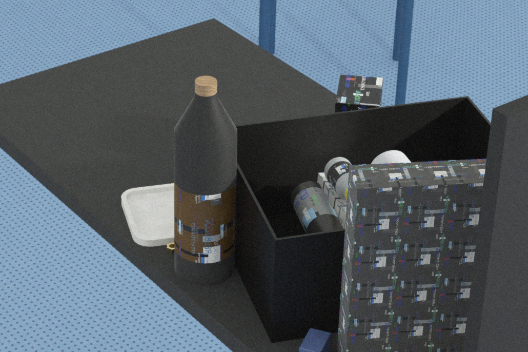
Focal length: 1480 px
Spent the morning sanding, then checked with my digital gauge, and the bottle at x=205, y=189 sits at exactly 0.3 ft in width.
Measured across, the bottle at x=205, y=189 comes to 0.3 ft.
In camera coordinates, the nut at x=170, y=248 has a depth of 7.6 ft.
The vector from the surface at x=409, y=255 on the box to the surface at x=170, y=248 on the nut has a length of 1.6 ft.
